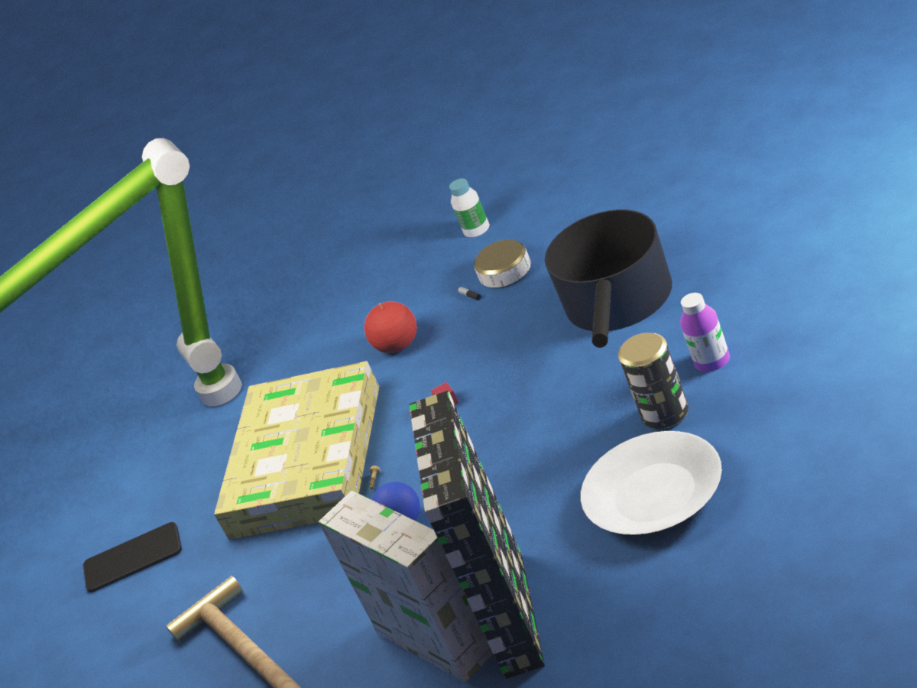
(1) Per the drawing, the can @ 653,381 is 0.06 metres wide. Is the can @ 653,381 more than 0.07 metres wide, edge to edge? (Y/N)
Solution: N
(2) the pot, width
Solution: 0.15 metres
